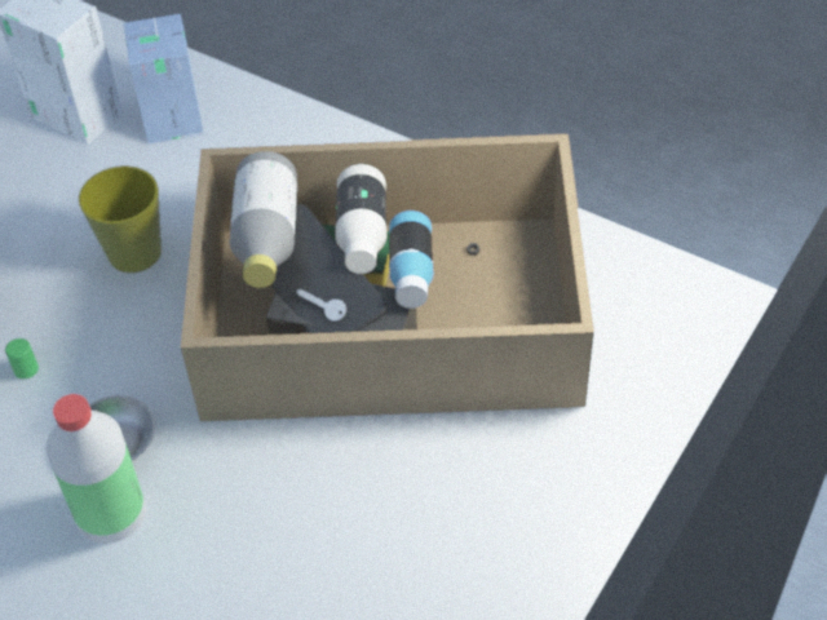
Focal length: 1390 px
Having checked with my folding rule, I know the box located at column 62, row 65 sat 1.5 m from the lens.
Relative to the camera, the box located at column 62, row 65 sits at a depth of 1.5 m.
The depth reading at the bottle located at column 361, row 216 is 1.3 m.
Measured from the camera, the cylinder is 1.4 m away.
